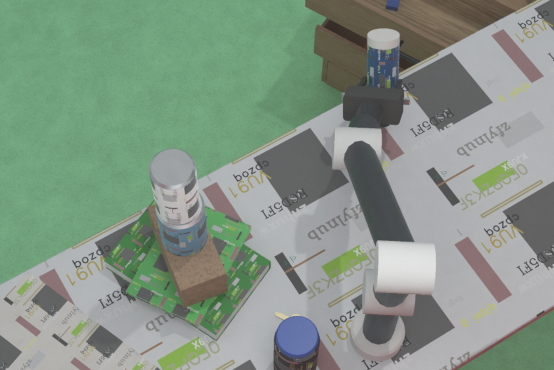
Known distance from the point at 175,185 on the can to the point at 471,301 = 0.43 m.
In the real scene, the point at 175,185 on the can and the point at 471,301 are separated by 0.43 m, point to point.
